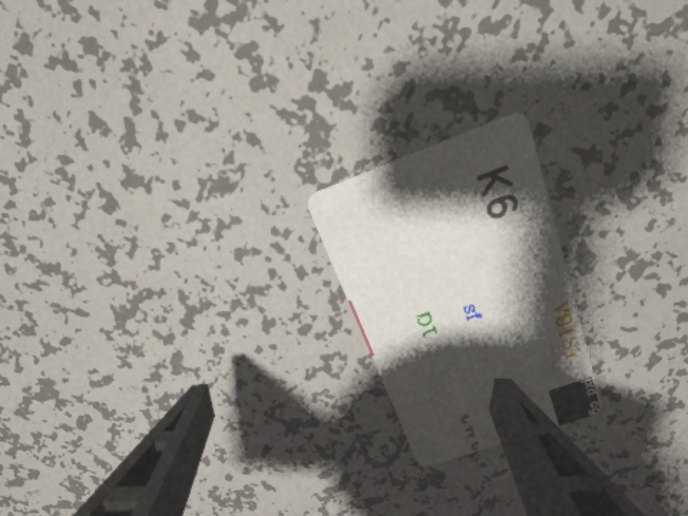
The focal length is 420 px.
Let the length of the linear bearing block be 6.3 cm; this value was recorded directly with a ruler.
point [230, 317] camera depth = 11 cm
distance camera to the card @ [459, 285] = 10.5 cm
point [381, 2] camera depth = 8.8 cm
